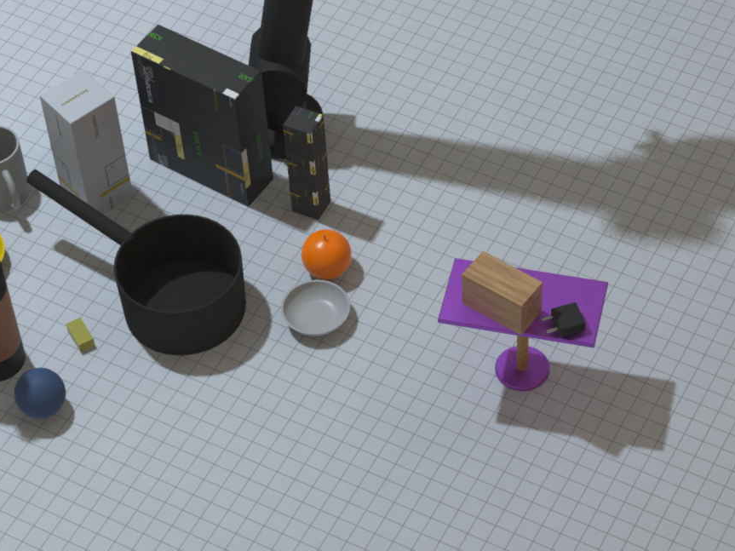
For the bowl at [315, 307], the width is 0.09 m.
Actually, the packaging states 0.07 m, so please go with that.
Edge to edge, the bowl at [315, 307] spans 0.07 m.
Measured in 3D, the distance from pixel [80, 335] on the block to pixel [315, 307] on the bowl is 0.24 m.
